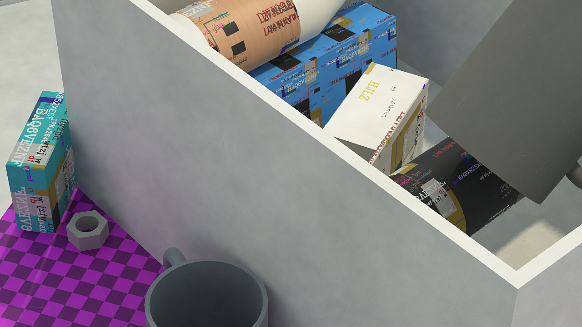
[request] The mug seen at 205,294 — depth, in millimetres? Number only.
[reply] 814
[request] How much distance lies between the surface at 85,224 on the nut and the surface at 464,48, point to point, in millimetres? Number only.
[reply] 324
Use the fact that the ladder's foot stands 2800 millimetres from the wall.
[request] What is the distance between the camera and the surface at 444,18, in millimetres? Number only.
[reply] 1001
